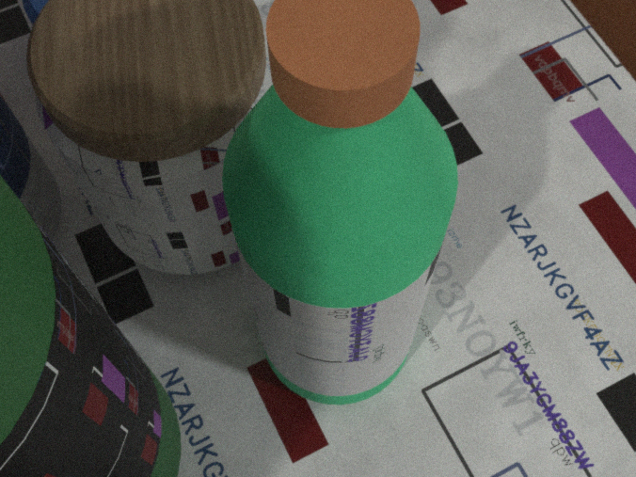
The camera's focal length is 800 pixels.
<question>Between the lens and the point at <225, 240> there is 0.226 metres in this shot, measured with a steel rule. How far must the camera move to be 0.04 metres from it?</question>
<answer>0.186 metres</answer>
